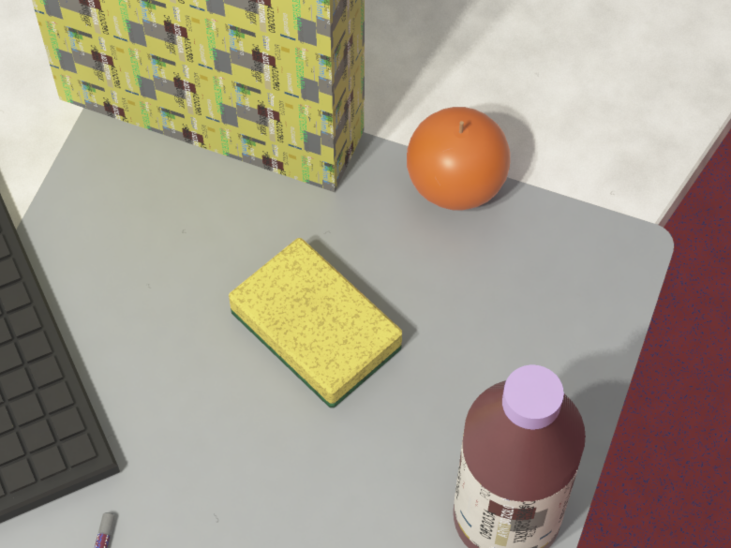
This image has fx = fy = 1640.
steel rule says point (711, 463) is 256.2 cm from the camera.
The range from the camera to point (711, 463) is 256.2 cm.
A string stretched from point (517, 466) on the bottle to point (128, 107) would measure 53.5 cm.
